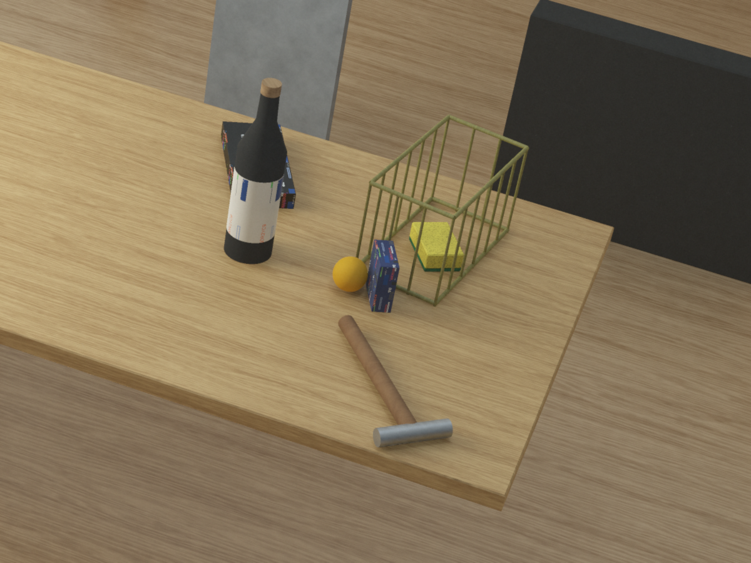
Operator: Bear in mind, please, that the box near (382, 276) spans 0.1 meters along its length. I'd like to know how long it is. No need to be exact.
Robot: 0.1 meters
